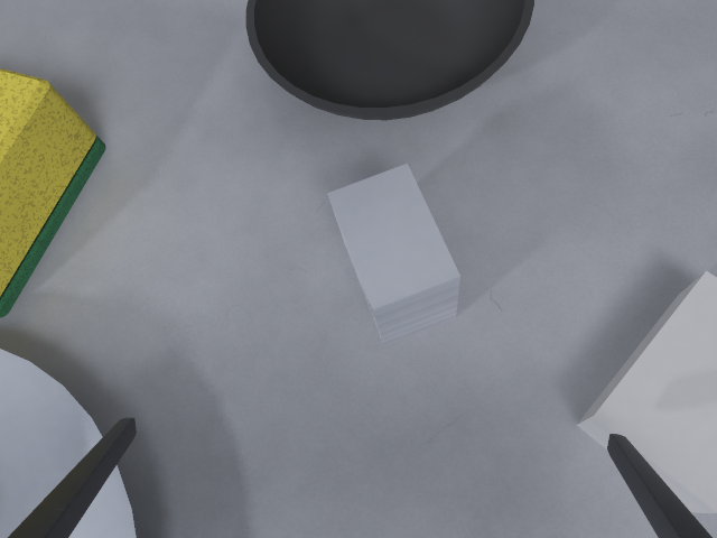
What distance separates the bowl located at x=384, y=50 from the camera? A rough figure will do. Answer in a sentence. I'd estimate 21 centimeters.
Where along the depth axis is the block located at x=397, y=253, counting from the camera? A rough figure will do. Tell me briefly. Close to 15 centimeters.
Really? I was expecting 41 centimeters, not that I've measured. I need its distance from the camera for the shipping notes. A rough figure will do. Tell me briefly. Estimated at 15 centimeters.
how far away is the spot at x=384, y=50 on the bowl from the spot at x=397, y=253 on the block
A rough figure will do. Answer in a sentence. I get 10 centimeters.
